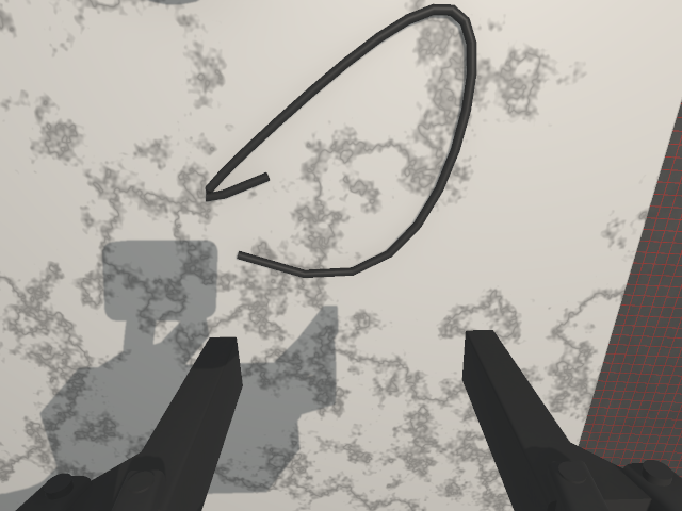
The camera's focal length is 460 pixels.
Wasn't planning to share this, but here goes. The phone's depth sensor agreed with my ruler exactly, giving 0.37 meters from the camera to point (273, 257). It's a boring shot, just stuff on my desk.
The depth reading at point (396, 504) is 0.46 meters.
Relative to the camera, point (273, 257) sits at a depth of 0.37 meters.
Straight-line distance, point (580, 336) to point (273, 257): 0.27 meters.
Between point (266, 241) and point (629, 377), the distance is 1.65 meters.
